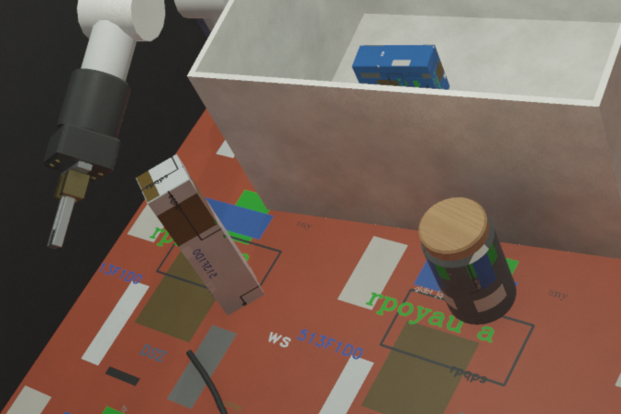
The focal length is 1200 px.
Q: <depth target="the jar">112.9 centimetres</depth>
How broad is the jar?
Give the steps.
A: Depth ≈ 112.9 cm (your figure)
Edges: (434, 274), (501, 247)
Size in the image = √((501 - 434)² + (274 - 247)²) = 72 px
Physical size = depth × size in the image / focal length = 112.9 × 72 / 1200 = 6.8 cm
